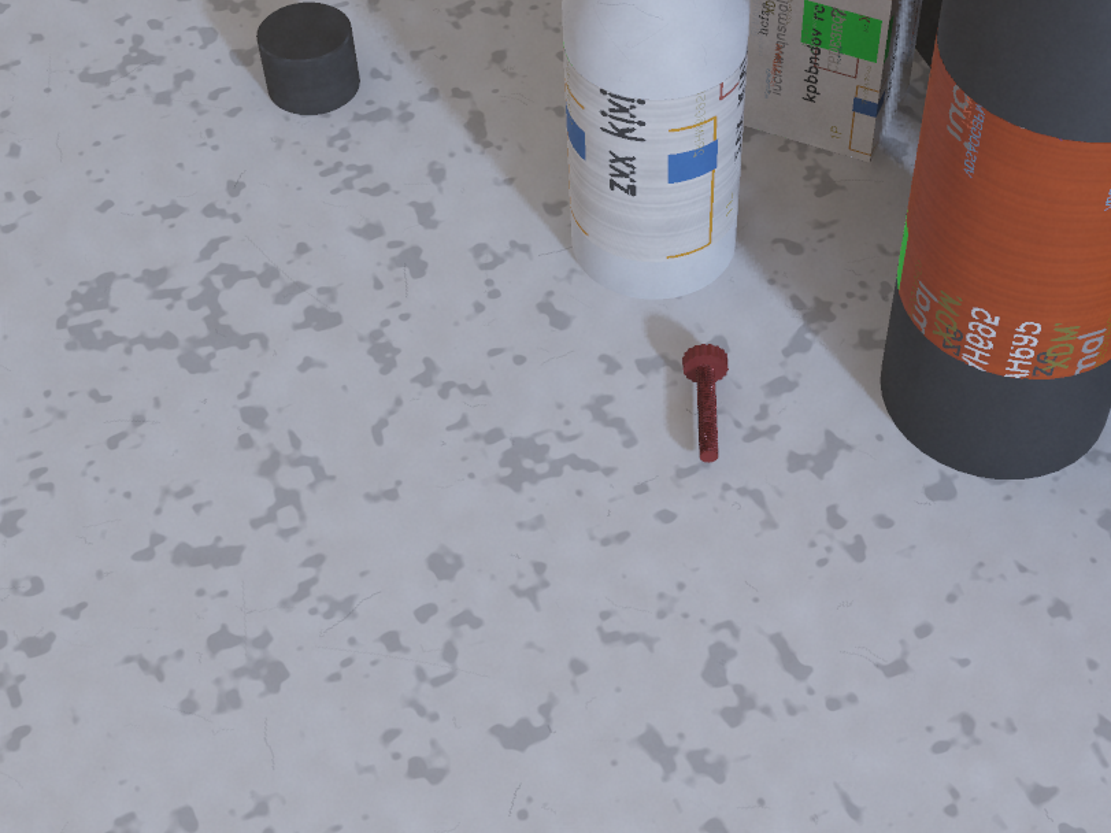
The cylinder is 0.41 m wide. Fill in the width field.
About 0.027 m, going by the photo. Is 0.41 m a typo?
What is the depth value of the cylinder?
about 0.506 m
